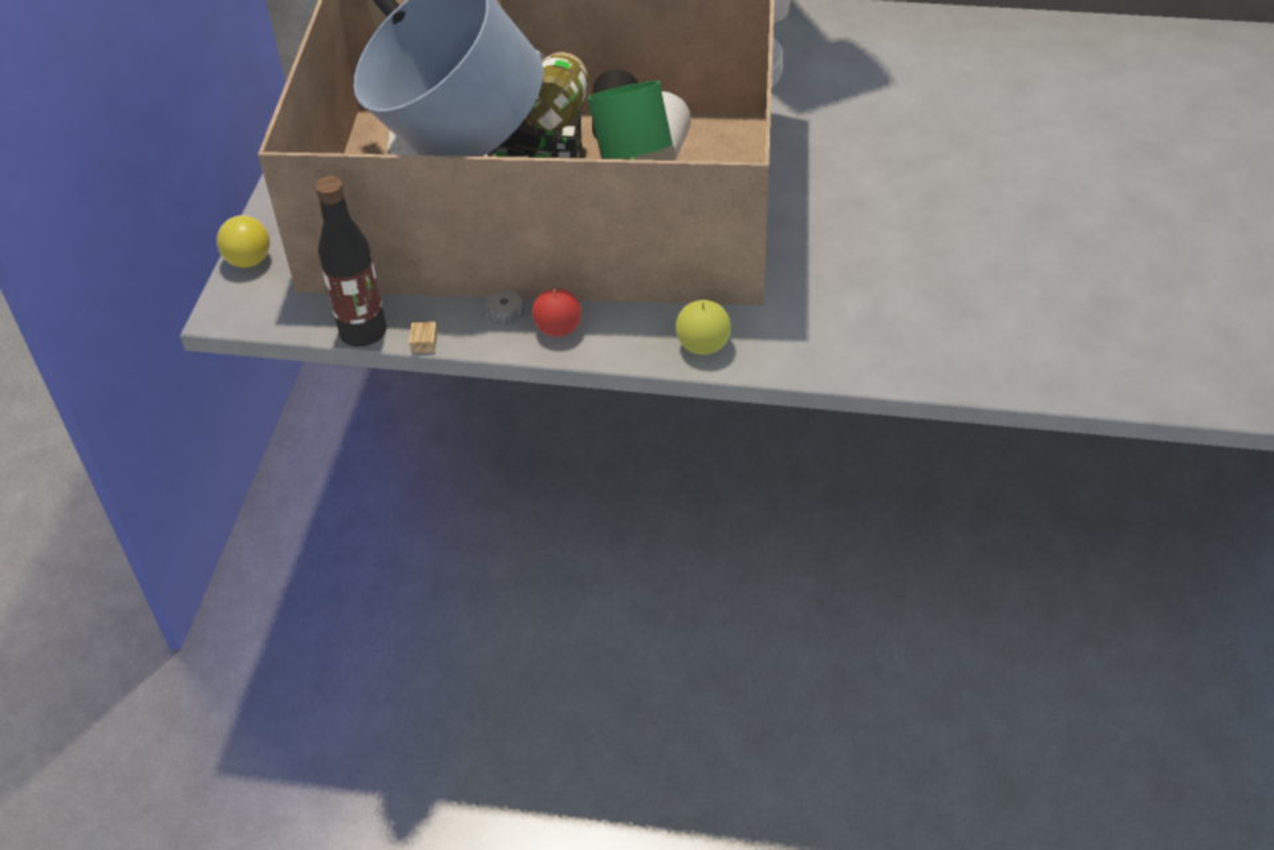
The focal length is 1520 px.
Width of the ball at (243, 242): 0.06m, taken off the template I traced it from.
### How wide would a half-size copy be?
0.03m

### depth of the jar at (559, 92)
1.79m

